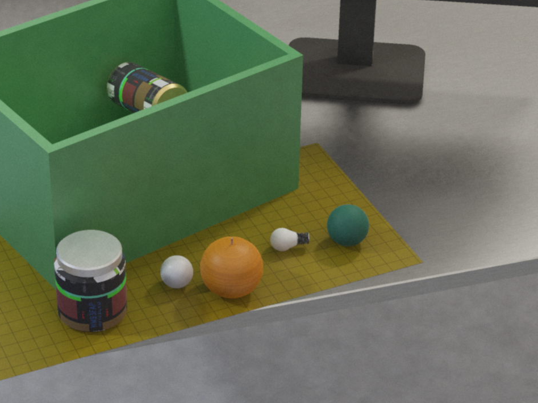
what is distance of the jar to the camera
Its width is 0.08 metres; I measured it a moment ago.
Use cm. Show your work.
Physical size = 8.0 cm (your figure)
Endpoints: (56, 282), (125, 279)
Size in the image = √((125 - 56)² + (282 - 279)²) = 69 px
Focal length ≈ 1600 px
Distance = focal length × physical size / size in the image = 1600 × 8.0 / 69 = 185.5 cm
